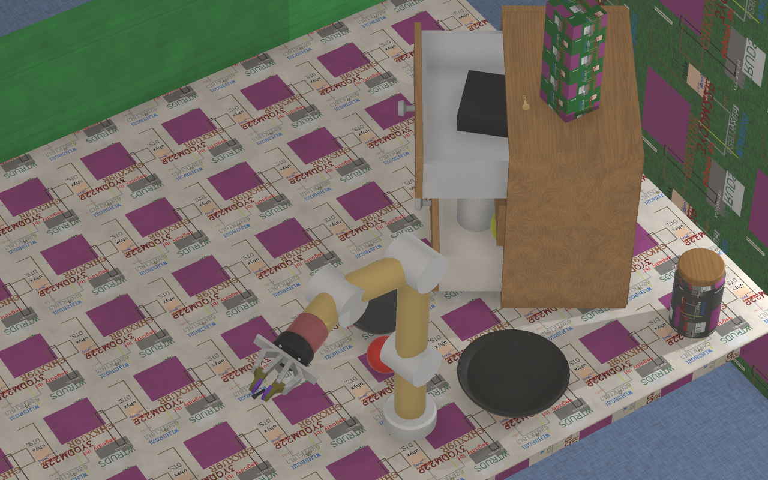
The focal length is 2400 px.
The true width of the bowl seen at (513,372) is 0.19 meters.
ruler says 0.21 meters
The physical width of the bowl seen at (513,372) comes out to 0.21 meters.
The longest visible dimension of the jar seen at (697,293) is 0.18 meters.
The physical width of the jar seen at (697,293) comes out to 0.09 meters.
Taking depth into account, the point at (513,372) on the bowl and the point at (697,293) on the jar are 0.38 meters apart.
